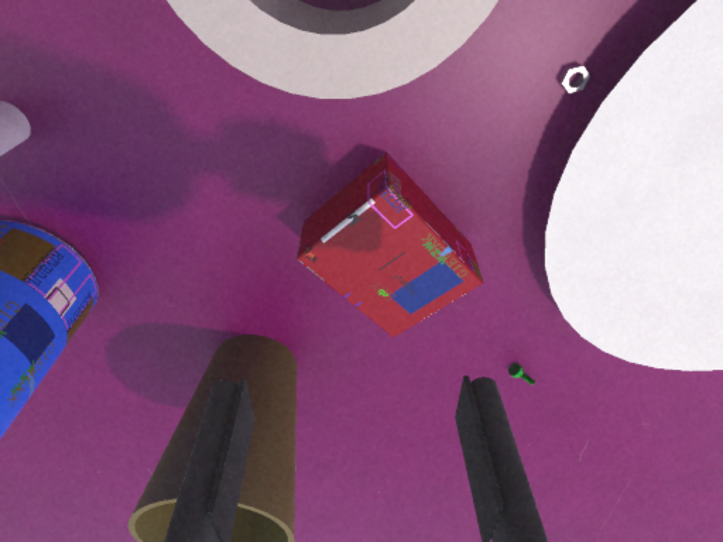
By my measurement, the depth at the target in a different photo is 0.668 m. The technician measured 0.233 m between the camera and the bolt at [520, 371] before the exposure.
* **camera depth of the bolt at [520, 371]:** 0.233 m
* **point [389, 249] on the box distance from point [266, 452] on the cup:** 0.094 m
